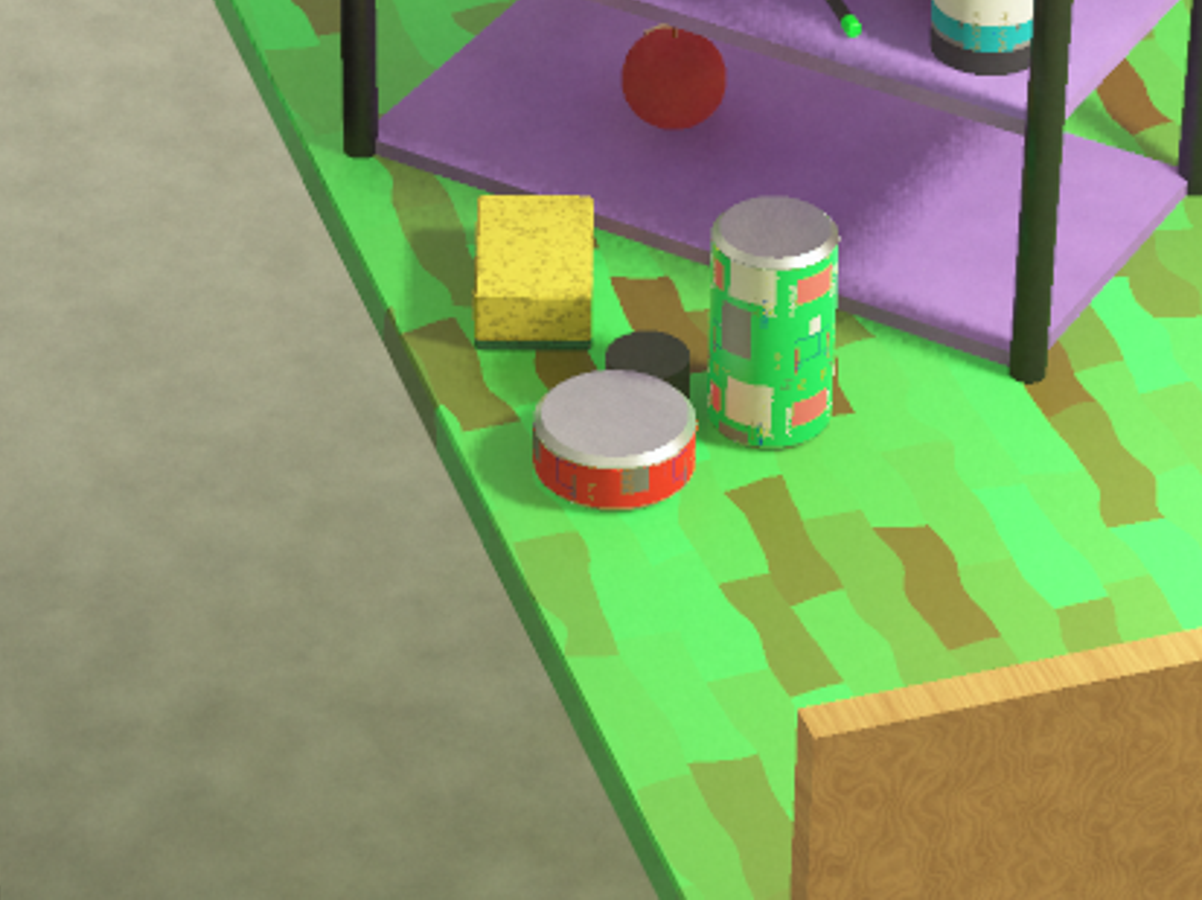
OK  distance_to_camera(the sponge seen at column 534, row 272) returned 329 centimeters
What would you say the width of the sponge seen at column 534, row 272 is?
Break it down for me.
Depth: about 329.0 cm (from the question)
Edges: (475, 273), (592, 273)
Span in the image = 592 - 475 = 117 px
Focal length: about 4960 px
Physical span = depth * span in the image / focal length = 329.0 * 117 / 4960 = 7.8 cm
